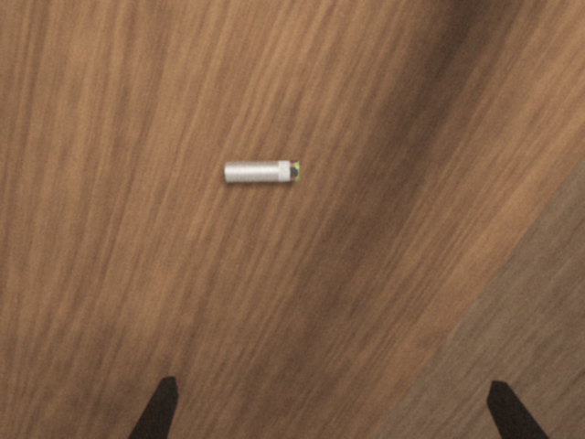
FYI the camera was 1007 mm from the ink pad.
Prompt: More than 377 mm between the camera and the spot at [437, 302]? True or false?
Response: true

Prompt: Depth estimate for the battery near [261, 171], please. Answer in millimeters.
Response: 362

